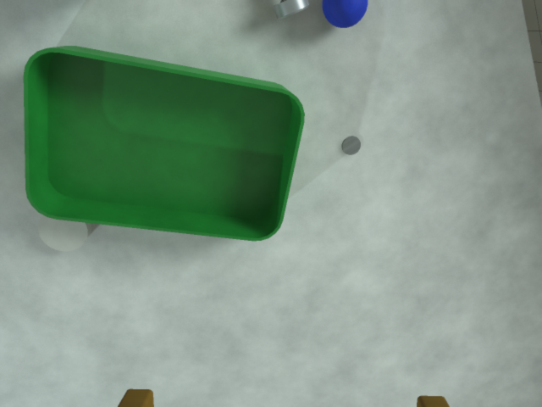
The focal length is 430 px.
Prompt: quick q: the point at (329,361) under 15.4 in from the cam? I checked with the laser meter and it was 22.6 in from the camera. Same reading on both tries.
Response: no

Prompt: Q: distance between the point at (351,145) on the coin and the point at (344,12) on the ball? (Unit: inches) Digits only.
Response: 5.4

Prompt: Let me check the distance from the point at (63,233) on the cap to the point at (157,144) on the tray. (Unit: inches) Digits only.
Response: 5.3

